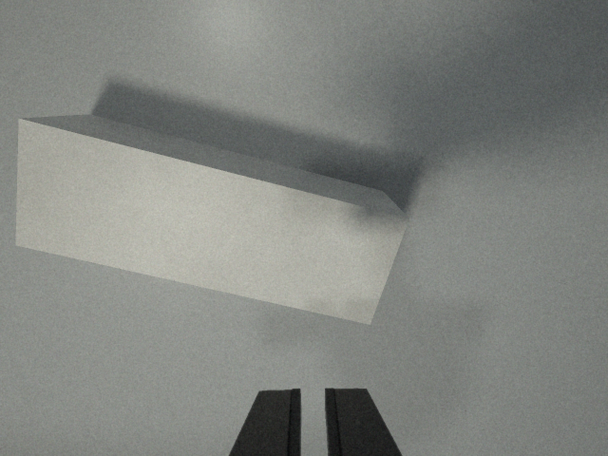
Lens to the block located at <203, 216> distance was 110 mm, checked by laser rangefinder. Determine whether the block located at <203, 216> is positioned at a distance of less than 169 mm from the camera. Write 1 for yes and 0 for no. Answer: 1
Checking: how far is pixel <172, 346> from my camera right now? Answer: approx. 167 mm
